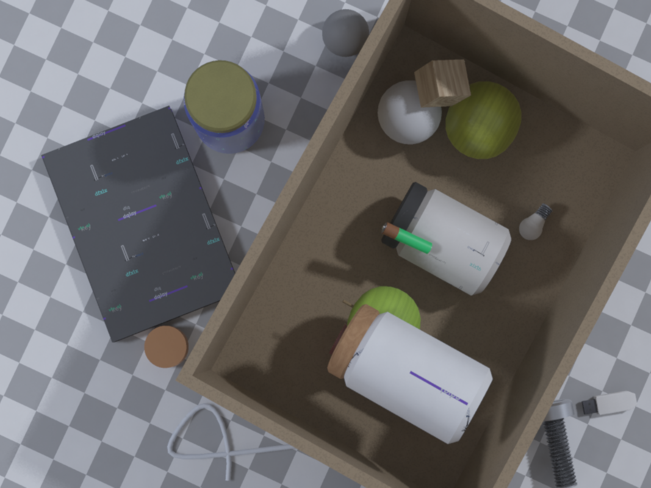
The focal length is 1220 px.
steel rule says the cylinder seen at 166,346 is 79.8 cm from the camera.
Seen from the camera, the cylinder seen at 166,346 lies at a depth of 79.8 cm.
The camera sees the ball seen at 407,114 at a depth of 78.2 cm.
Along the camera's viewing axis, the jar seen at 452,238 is 76.8 cm out.
